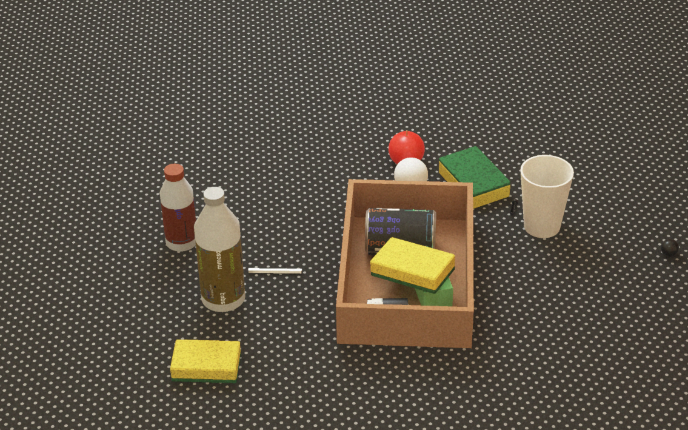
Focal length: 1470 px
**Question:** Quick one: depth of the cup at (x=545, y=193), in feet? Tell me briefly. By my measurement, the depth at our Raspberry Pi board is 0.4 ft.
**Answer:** I'd estimate 7.5 ft.

